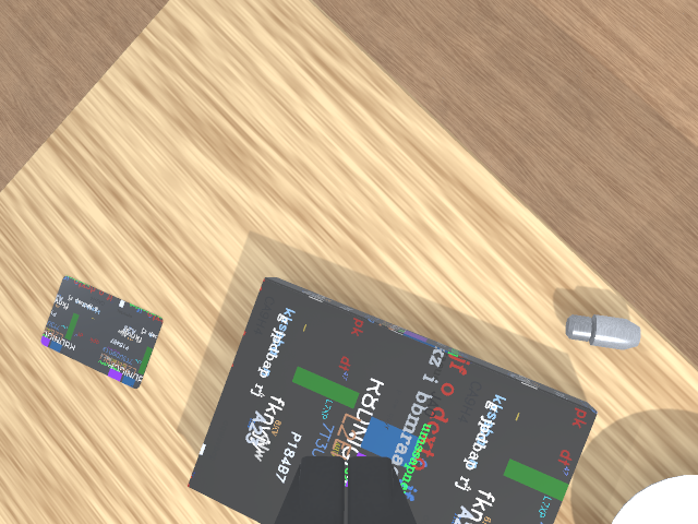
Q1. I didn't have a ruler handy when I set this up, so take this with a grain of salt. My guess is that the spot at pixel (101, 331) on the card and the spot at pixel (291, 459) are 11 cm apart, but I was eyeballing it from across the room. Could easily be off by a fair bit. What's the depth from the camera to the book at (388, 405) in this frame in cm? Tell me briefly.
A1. Roughly 32.7 cm from the viewpoint.

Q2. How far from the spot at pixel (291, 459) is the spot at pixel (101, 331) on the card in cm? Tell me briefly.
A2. Roughly 16.8 cm in a straight line.

